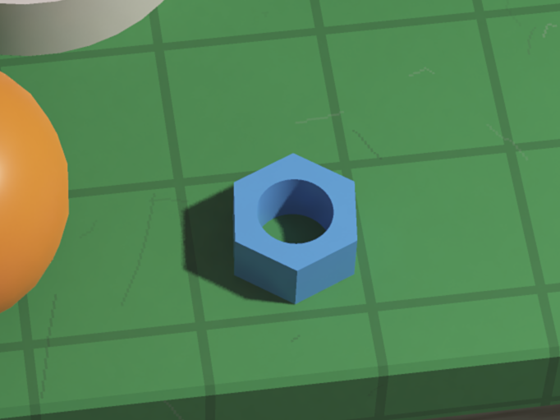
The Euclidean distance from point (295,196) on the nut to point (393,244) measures 0.03 metres.
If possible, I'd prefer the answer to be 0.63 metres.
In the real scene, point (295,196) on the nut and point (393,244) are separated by 0.03 metres, point to point.
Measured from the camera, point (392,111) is 0.86 metres away.
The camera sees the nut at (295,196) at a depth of 0.83 metres.
